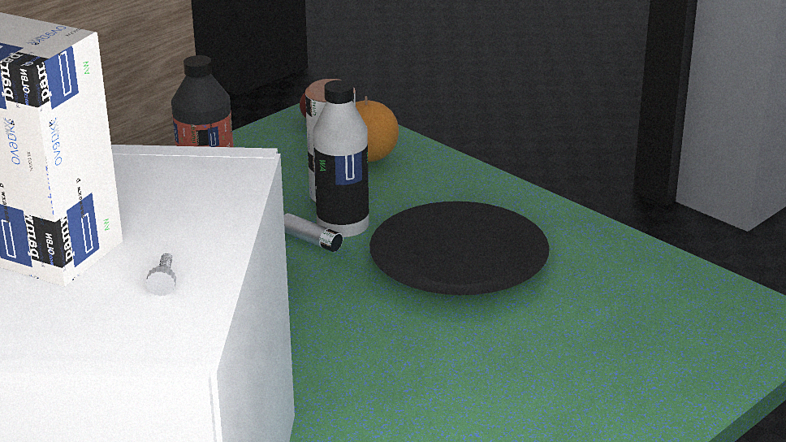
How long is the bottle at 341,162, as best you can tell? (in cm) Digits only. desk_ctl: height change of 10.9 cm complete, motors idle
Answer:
16.6
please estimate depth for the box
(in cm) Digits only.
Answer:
87.2
